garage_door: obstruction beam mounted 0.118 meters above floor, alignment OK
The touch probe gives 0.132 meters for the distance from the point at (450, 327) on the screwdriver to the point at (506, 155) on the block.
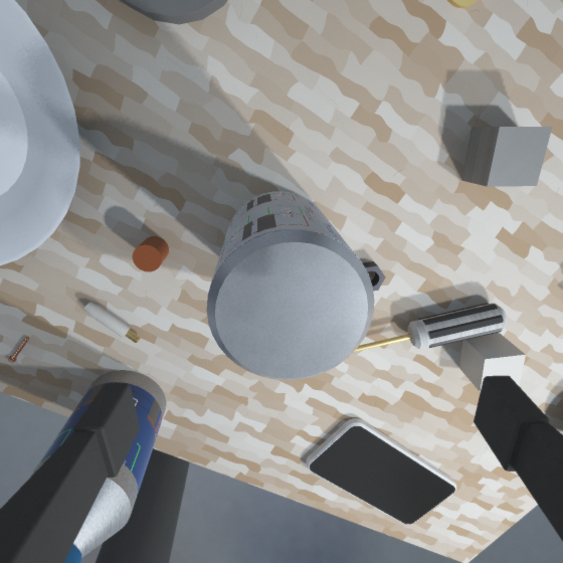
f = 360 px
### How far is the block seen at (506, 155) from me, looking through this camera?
0.231 meters

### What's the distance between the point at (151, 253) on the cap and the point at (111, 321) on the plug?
0.075 meters

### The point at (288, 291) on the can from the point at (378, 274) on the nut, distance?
0.139 meters

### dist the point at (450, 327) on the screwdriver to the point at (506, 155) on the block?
0.132 meters

